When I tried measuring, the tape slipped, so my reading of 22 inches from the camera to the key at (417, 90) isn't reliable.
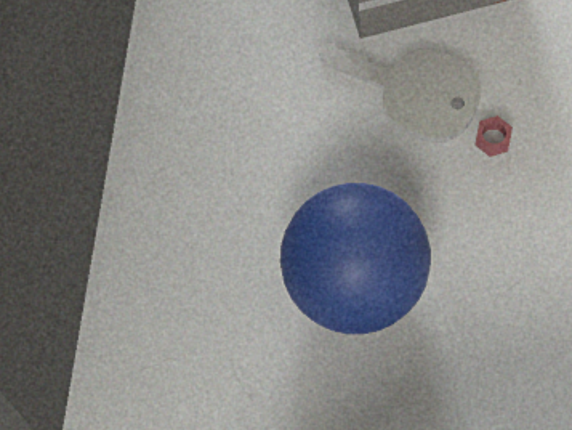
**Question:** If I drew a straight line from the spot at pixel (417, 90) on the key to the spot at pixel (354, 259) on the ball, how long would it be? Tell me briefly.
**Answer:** Looks like 3 inches.

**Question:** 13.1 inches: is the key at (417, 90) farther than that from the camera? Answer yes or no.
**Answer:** yes

